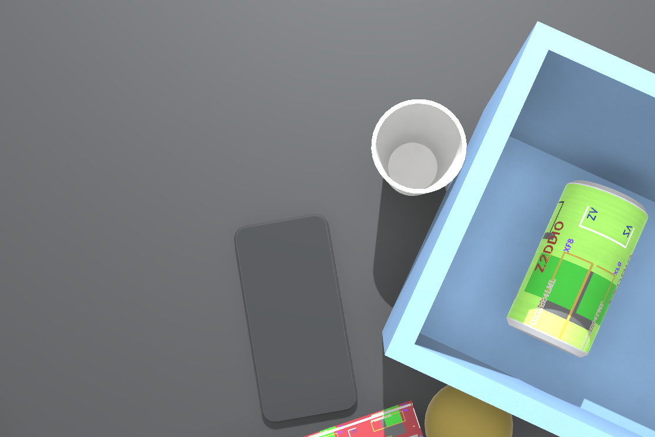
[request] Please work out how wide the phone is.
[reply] Approx. 3 inches
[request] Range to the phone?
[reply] Approx. 25.2 inches
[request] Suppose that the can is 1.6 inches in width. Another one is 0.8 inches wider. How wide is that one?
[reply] 2.4 inches
